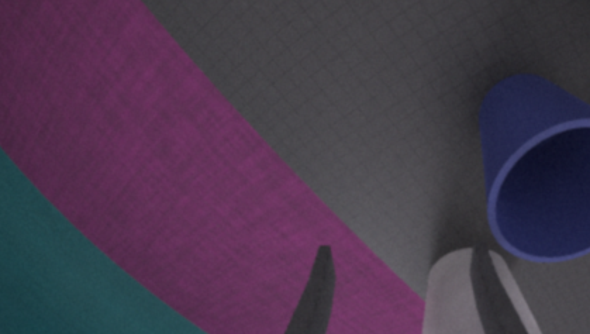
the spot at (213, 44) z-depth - 20.2 centimeters
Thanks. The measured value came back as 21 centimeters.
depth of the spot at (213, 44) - 21 centimeters
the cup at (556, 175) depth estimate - 17.4 centimeters
